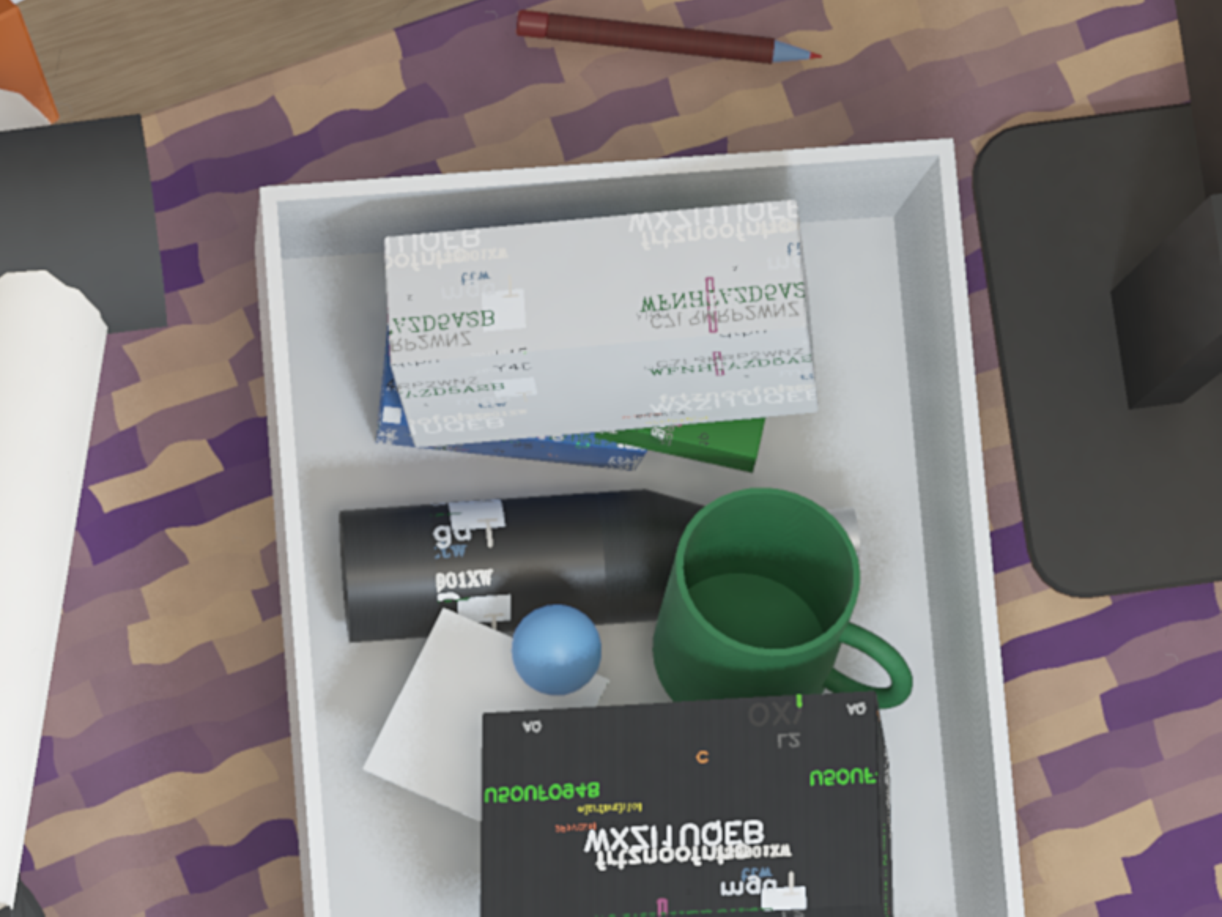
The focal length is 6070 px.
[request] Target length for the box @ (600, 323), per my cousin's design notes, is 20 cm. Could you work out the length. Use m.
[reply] Along its longest axis, the box @ (600, 323) measures 0.18 metres.
